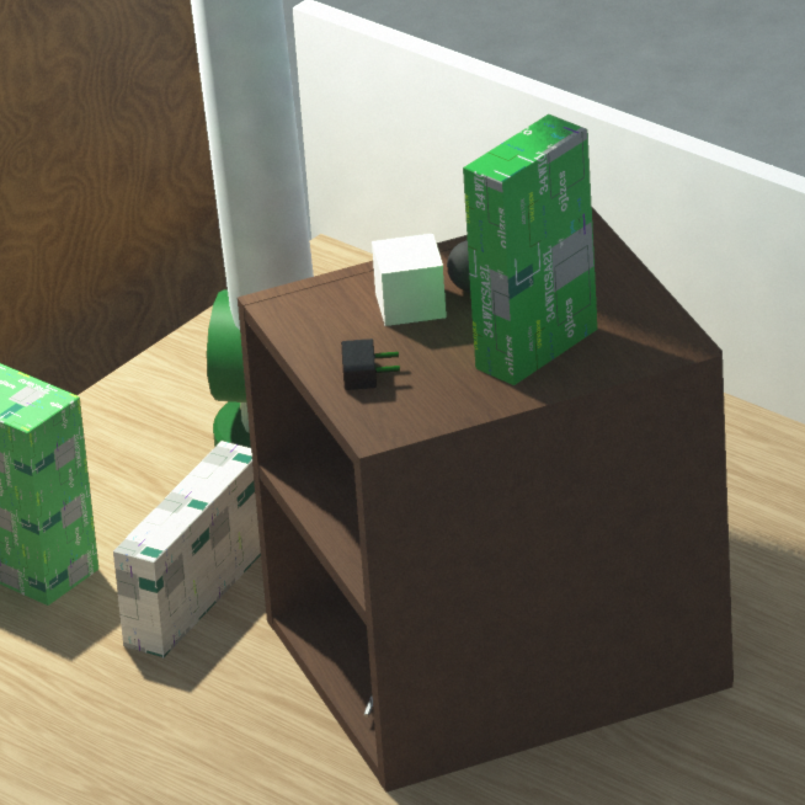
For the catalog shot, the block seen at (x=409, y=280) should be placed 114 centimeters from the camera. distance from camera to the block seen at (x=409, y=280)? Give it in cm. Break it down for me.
Real size ≈ 5.0 cm
Opposite edges: (376, 284), (441, 275)
Apparent size = √((441 − 376)² + (284 − 275)²) = 66 px
Focal length ≈ 5180 px
Depth = focal length × real size ÷ apparent size = 5180 × 5.0 ÷ 66 = 392.4 cm
